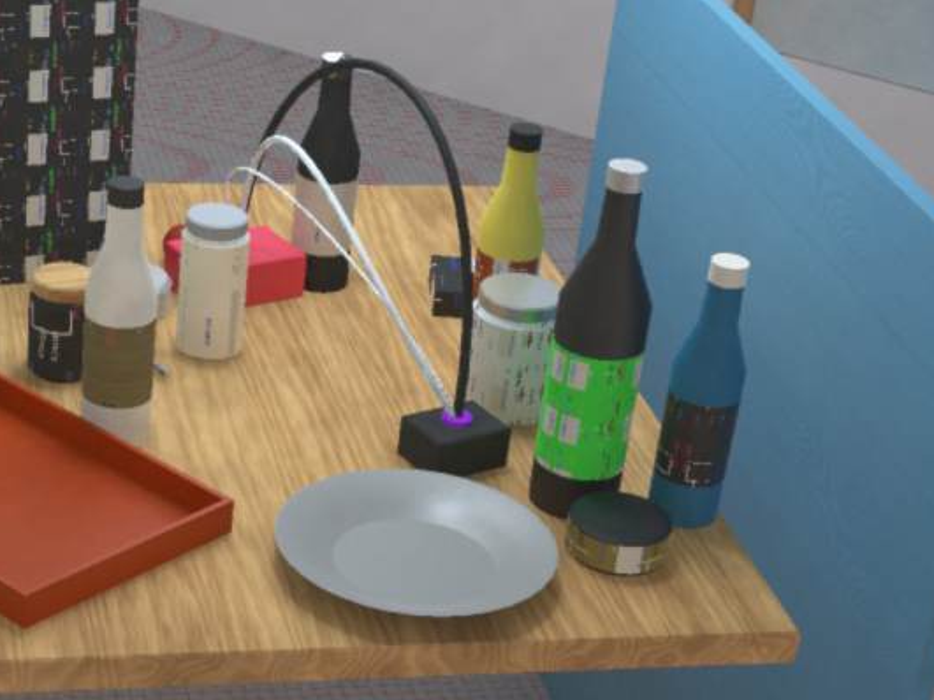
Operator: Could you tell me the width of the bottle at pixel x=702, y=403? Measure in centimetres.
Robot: 6cm.
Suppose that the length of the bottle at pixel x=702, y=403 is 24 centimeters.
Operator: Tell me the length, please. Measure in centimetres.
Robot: 24cm.
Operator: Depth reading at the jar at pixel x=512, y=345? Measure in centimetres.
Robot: 199cm.
